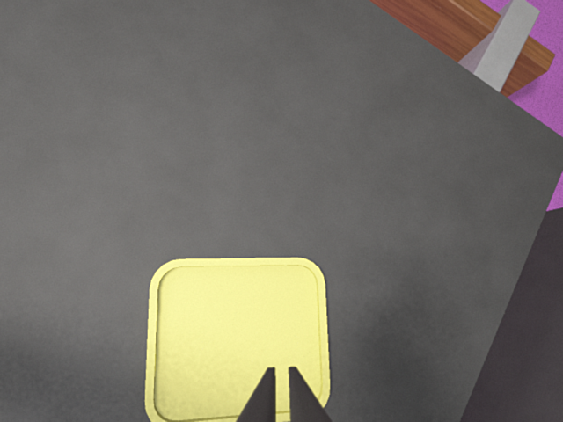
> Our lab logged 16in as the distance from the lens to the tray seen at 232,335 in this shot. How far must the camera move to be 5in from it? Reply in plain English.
Going by the figure you gave, it's 11in.
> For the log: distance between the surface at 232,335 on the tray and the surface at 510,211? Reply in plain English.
Straight line: 16in.
